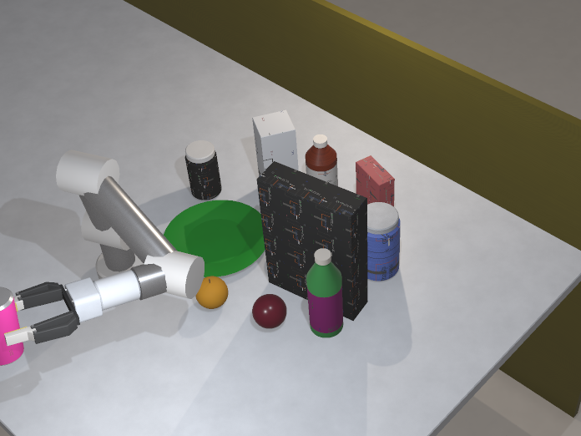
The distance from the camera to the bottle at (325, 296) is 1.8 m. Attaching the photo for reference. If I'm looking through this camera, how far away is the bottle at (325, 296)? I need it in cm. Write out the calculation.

Depth ≈ 180.0 cm (as stated)
So the depth is 180.0 cm.
